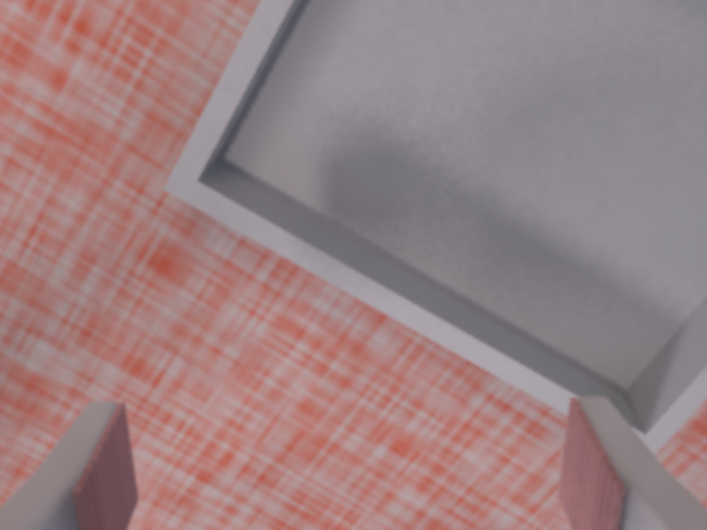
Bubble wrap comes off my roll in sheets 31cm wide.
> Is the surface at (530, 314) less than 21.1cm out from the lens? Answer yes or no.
no
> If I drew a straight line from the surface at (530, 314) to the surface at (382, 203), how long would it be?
roughly 6.5cm
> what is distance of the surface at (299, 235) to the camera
22.3cm from the camera.
